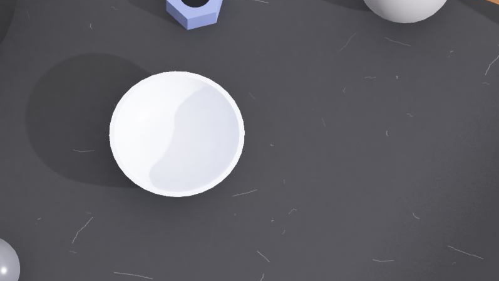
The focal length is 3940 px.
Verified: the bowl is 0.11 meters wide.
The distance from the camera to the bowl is 3.26 meters.
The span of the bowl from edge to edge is 0.11 meters.
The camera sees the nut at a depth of 3.28 meters.
